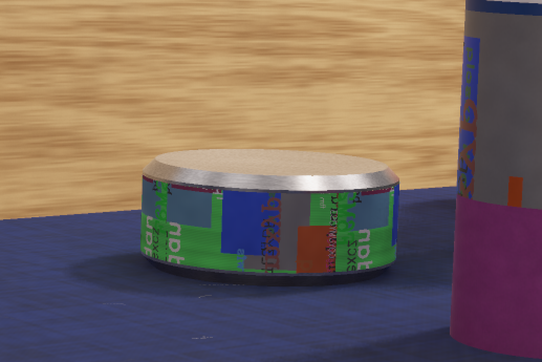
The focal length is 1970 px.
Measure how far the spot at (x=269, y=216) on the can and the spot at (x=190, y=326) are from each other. 7.2 cm
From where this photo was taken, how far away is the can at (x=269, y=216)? 61 cm
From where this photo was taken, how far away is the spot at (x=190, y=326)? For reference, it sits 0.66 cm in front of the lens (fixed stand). I think there's been a mix-up: it looks like 54.8 cm, not 0.66 cm.
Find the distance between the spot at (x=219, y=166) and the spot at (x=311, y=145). 64.4 cm
